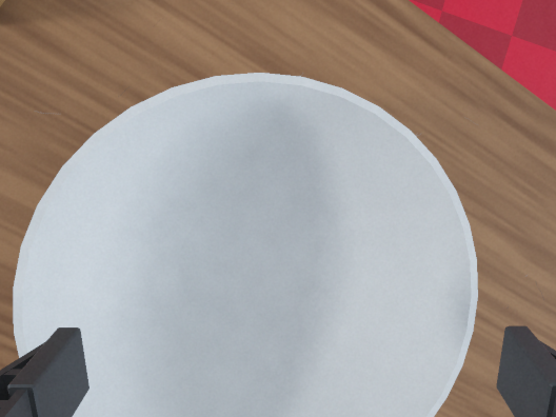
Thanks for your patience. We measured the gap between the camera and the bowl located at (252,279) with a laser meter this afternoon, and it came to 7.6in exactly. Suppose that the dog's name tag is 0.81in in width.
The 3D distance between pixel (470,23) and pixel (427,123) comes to 1.7in.
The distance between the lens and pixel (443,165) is 7.9in.
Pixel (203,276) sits 7.5in from the camera.
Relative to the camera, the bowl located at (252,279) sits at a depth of 7.6in.
